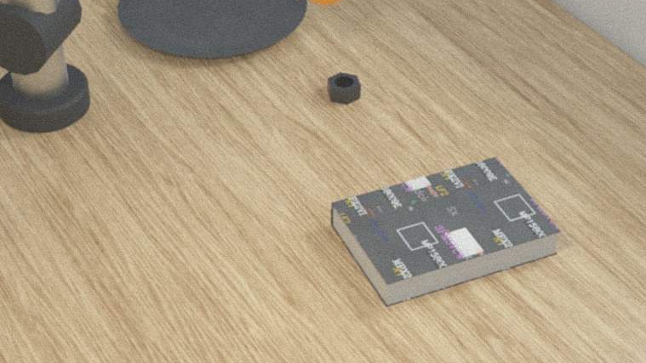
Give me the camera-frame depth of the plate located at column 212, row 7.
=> ~6 ft
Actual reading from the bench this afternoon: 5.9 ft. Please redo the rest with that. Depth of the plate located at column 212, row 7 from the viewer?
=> 5.9 ft
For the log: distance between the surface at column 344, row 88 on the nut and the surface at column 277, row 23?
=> ~0.6 ft
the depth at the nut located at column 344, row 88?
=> ~5.3 ft
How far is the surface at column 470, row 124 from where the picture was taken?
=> ~5.3 ft
